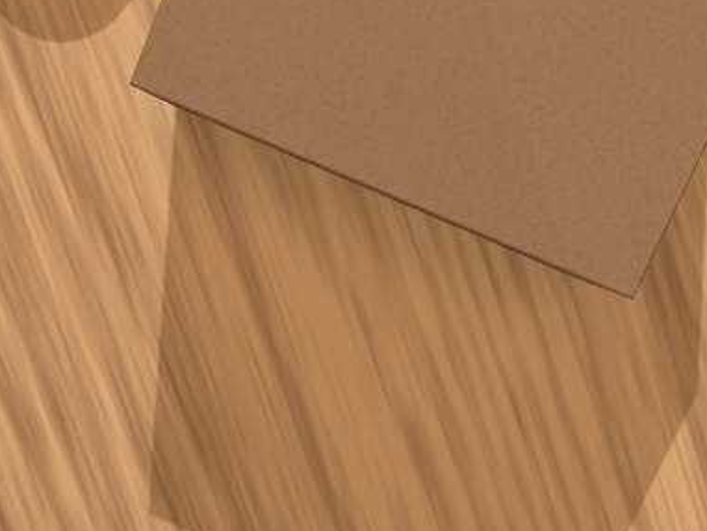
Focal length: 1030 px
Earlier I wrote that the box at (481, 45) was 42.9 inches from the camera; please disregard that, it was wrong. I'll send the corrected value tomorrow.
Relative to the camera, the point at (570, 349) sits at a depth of 16.6 inches.
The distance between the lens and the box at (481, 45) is 12.8 inches.
